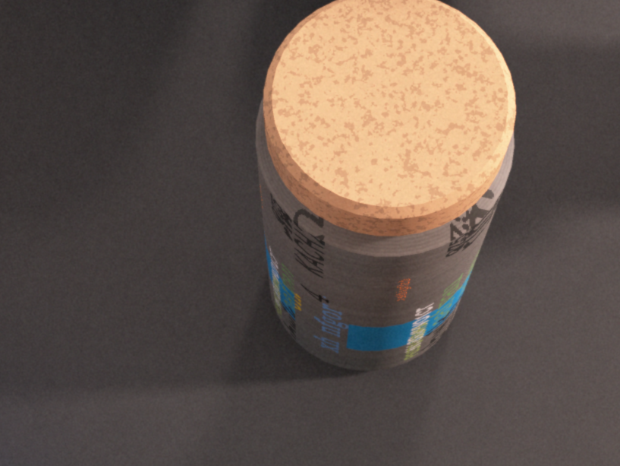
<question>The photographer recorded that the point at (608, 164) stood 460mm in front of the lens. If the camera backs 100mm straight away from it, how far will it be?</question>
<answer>560mm</answer>
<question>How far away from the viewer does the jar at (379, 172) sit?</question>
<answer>297mm</answer>
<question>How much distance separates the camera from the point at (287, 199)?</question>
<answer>316mm</answer>
